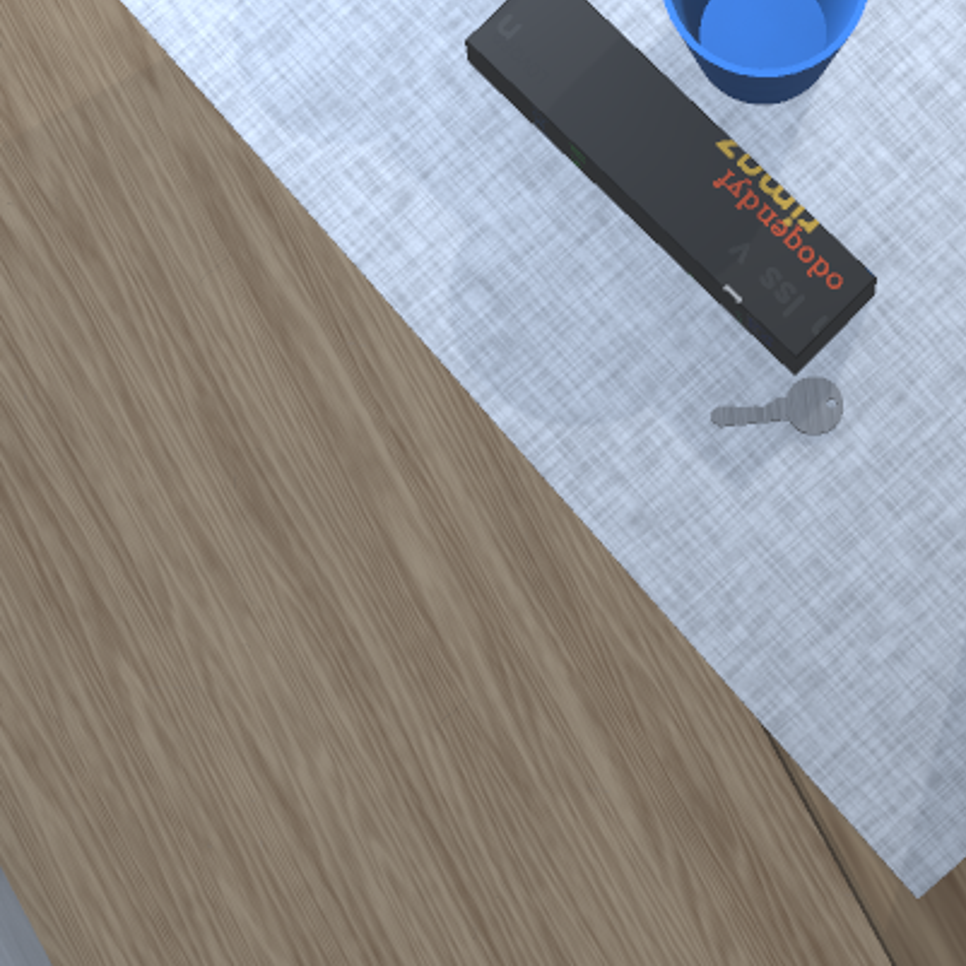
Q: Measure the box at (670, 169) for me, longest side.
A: 18 centimetres
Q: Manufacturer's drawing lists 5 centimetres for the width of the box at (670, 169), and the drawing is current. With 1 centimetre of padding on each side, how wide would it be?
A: 7 centimetres
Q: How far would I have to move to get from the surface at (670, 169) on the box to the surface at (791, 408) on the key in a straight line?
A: 11 centimetres
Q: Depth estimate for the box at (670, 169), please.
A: 244 centimetres
